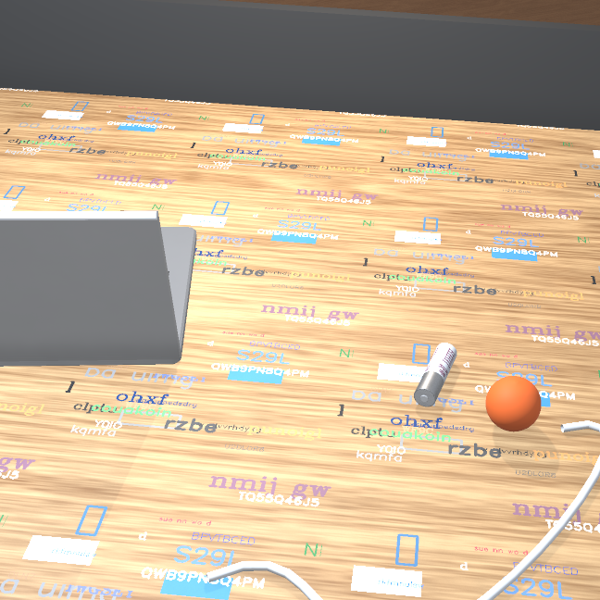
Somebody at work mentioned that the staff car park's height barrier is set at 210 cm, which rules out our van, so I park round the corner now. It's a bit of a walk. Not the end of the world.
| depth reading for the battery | 84.6 cm |
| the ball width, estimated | 4.2 cm |
